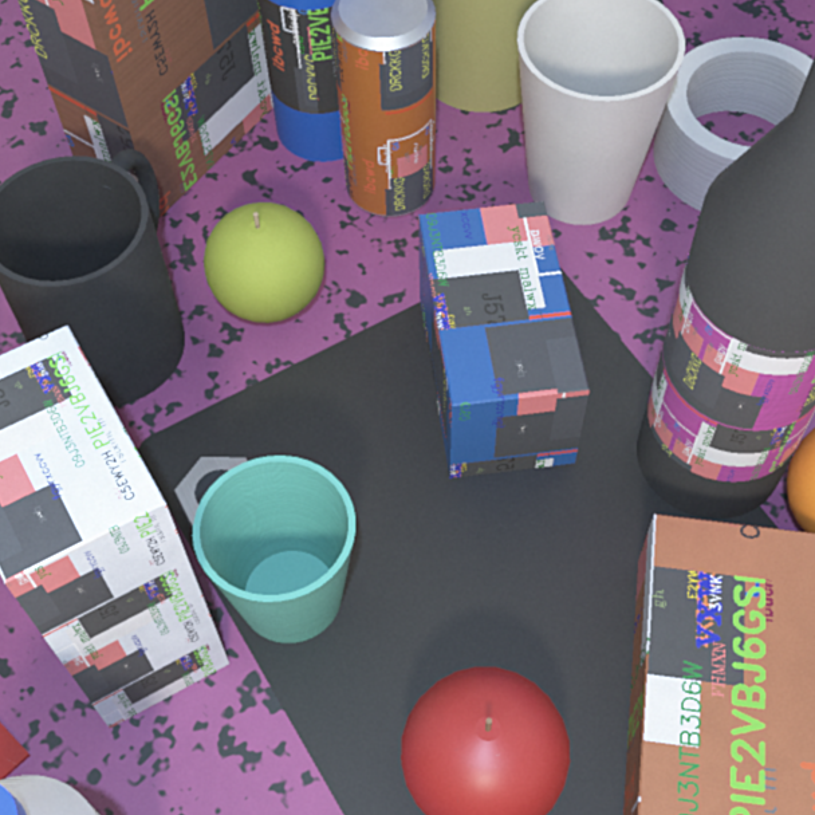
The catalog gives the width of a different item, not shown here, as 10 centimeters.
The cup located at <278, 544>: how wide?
7 centimeters
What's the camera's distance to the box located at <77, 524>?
45.4 centimeters
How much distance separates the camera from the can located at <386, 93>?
65.3 centimeters
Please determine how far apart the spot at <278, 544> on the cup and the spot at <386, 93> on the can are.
23.9 centimeters
